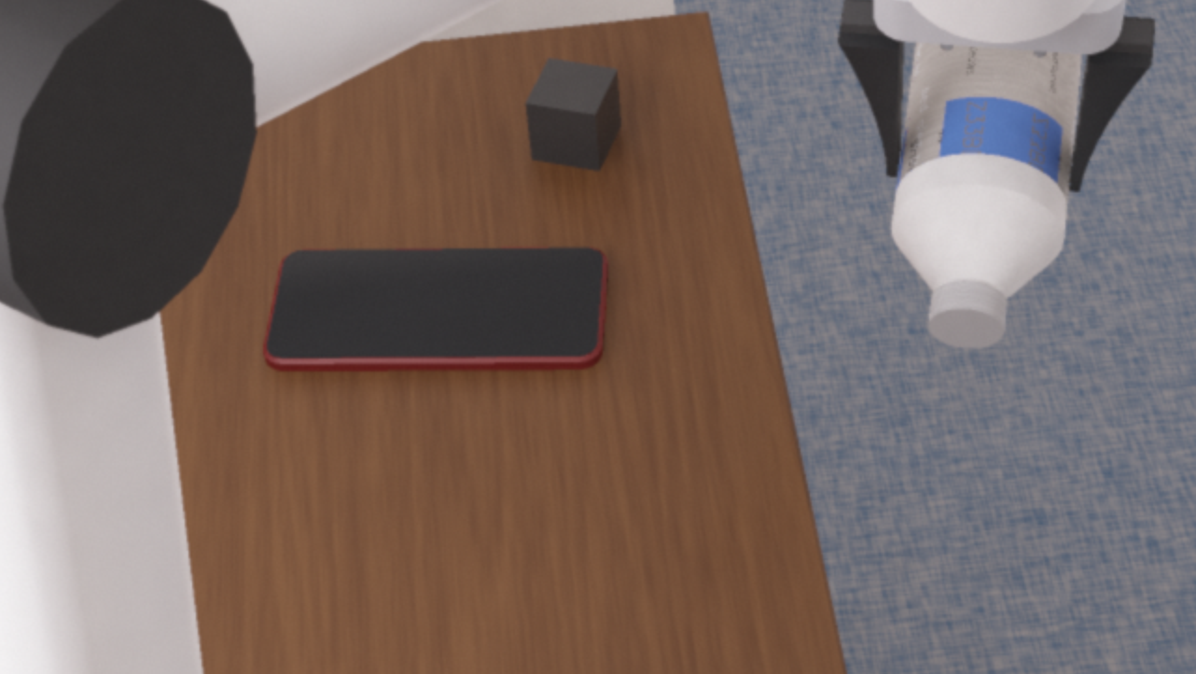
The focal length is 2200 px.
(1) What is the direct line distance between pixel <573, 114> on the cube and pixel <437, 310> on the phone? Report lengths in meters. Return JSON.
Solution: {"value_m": 0.124}
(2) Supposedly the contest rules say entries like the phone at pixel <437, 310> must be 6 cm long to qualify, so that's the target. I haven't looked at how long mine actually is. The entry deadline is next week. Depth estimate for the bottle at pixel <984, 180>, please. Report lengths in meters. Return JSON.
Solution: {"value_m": 0.861}
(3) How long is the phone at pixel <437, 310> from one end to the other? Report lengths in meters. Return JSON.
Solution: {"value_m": 0.153}
